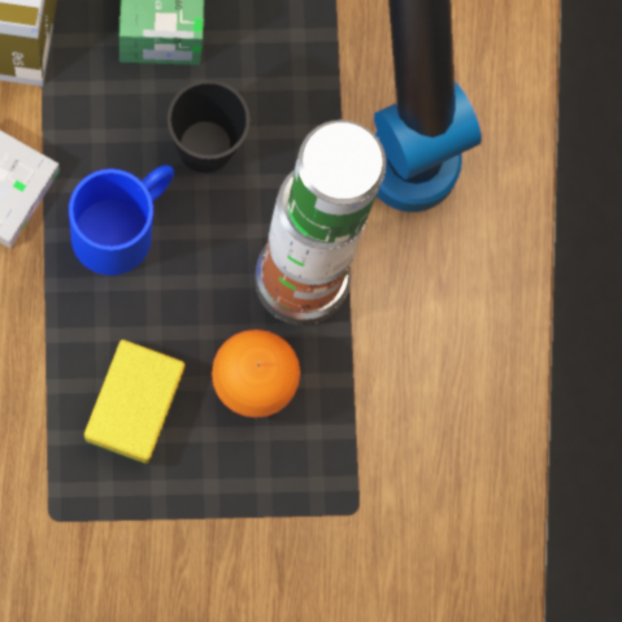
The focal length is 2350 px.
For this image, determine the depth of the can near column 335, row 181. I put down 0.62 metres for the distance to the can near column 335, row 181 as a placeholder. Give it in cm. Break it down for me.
True size ≈ 6.3 cm
Edge pixels: (295, 171), (377, 192)
Size in pixels = √((377 − 295)² + (192 − 171)²) = 85 px
Distance = focal length × true size / size in pixels = 2350 × 6.3 / 85 = 174.2 cm
